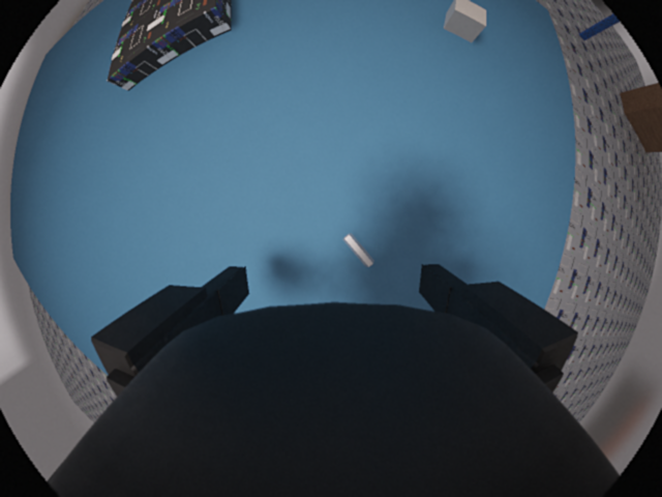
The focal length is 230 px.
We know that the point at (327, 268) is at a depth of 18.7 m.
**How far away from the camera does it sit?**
It looks closer to 18.7 centimeters, so I'd double-check that 18.7 m.

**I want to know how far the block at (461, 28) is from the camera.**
Estimated at 12.5 centimeters.

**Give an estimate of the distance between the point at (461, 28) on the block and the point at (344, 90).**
They're about 15.3 centimeters apart.

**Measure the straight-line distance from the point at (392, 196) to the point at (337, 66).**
Close to 12.5 centimeters.

